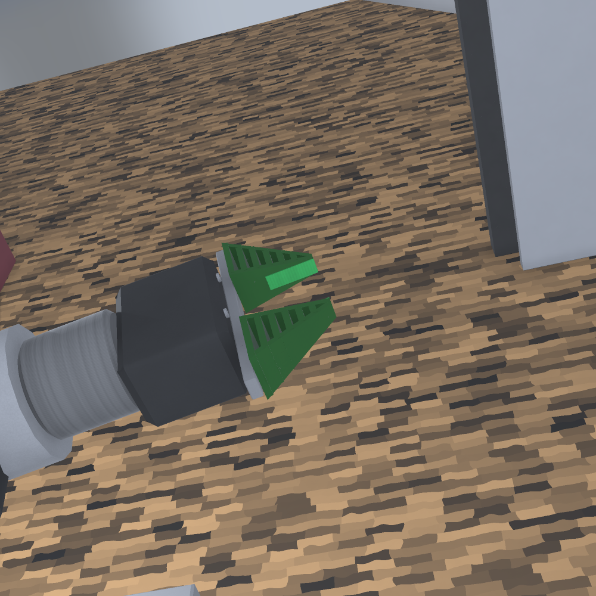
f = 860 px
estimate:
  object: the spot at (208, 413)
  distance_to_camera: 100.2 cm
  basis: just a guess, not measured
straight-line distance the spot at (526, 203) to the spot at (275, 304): 73.2 cm.
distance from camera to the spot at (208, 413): 208.5 cm.
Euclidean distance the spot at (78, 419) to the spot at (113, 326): 4.9 cm.
